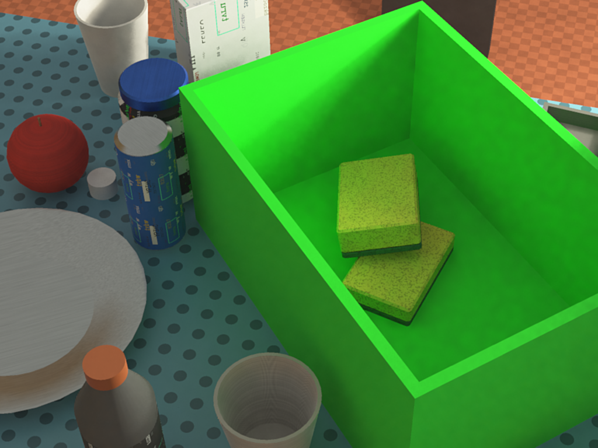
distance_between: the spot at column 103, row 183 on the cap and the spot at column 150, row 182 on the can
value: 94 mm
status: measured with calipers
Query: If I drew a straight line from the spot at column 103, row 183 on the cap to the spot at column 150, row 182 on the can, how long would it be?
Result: 94 mm.
